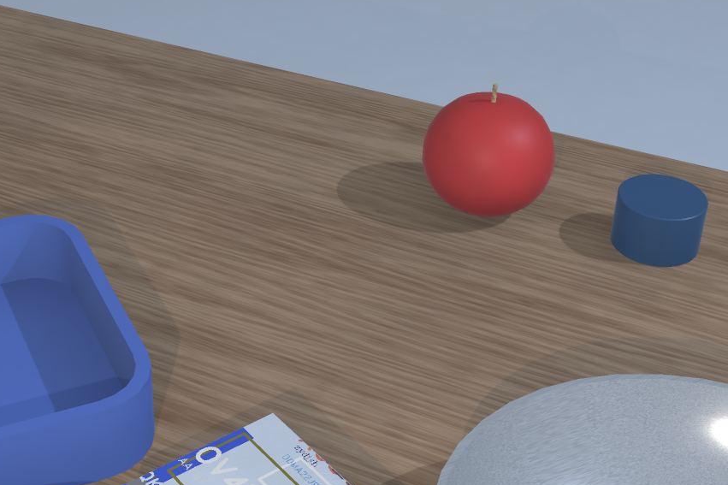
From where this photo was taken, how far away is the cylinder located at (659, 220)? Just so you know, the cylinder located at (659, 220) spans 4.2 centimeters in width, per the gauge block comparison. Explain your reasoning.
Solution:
True size ≈ 4.2 cm (your figure)
Edge pixels: (614, 211), (702, 229)
Size in the image = √((702 - 614)² + (229 - 211)²) = 90 px
Focal length ≈ 1340 px
Depth = focal length × true size / size in the image = 1340 × 4.2 / 90 = 62.5 cm
